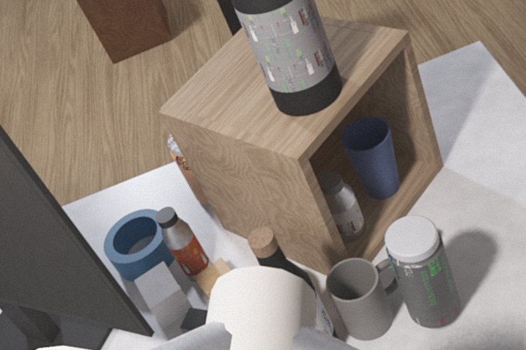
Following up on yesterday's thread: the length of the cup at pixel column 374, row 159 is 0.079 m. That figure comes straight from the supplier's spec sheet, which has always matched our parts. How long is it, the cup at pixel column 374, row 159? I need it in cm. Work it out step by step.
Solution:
Real span ≈ 7.9 cm (from the question)
No estimate is needed, so the answer is 7.9 cm.
